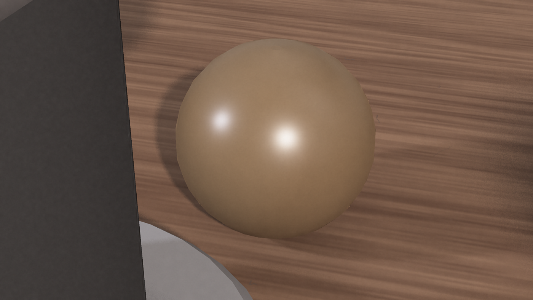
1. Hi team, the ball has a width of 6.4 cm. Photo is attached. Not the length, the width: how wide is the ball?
6.4 cm.
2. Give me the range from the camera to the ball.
Approximately 26.8 cm.
